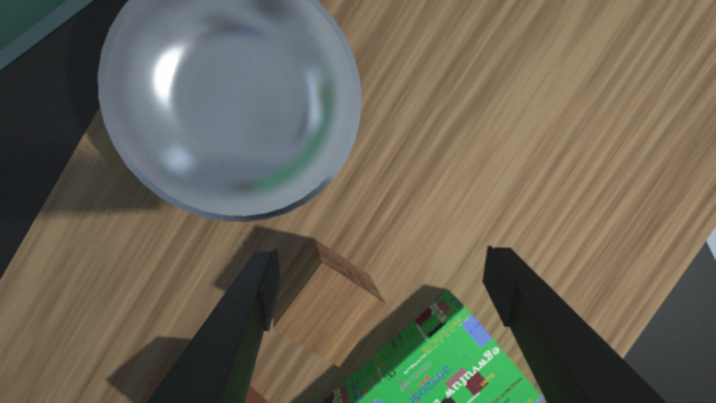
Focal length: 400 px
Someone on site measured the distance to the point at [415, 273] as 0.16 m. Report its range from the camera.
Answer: 0.16 m.
